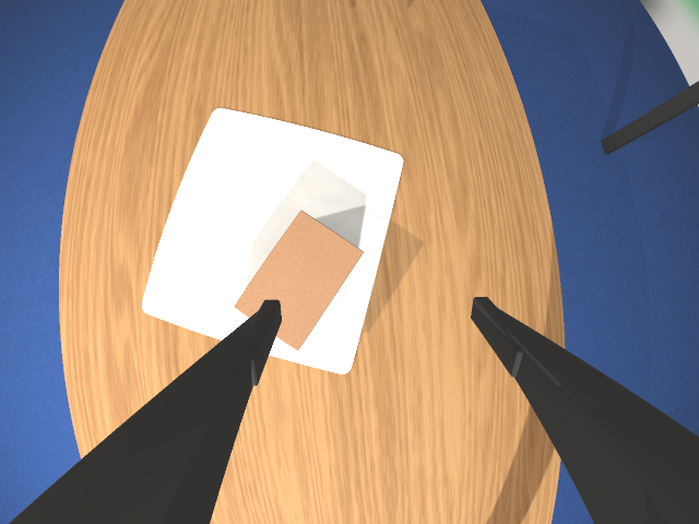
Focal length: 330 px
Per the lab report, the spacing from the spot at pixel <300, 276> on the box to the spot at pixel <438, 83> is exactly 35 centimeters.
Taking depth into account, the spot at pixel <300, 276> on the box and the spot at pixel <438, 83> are 35 centimeters apart.
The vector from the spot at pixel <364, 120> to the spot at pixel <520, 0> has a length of 254.1 centimeters.
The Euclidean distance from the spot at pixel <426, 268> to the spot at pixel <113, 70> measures 56.3 centimeters.
